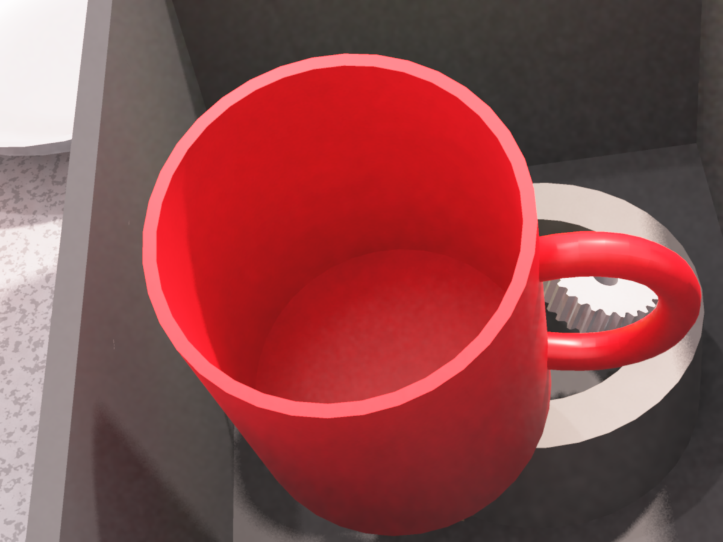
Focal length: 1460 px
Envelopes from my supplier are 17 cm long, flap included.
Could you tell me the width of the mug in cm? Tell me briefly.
Around 9 cm across.
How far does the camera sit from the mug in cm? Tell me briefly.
Roughly 42 cm.
